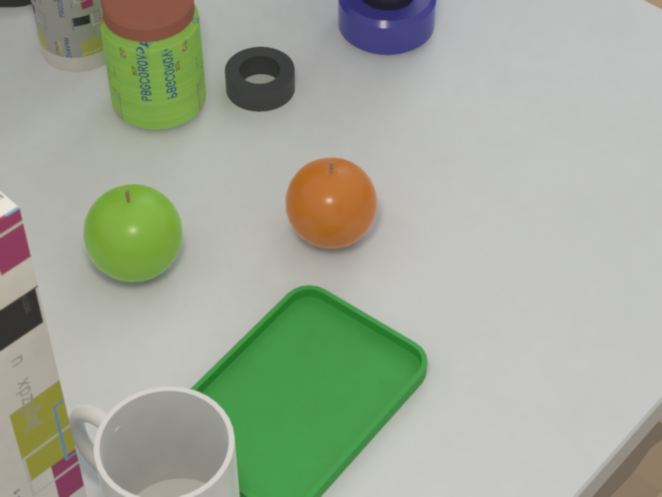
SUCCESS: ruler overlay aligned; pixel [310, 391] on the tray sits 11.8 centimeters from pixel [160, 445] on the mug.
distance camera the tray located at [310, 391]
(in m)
0.943 m
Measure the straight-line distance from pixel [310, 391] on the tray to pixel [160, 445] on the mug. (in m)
0.118 m
